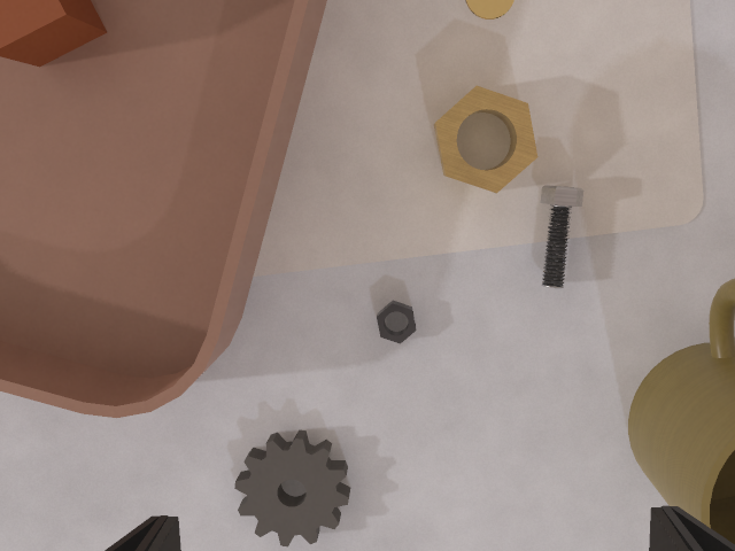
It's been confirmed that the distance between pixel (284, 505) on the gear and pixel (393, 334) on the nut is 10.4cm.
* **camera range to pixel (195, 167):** 38.9cm.
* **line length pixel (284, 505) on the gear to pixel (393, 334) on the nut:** 10.4cm.
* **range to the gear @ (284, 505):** 40.2cm.
